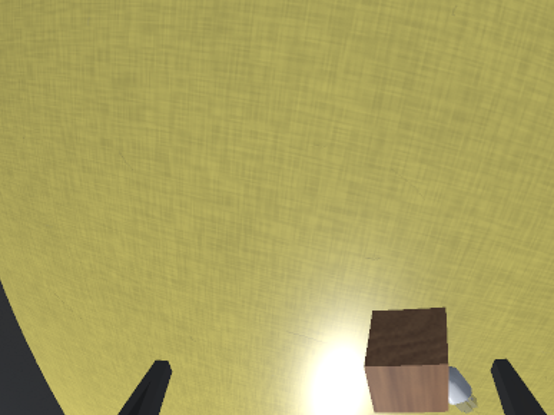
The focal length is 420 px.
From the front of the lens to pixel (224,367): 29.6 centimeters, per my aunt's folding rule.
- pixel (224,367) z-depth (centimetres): 29.6
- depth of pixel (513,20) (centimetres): 13.9
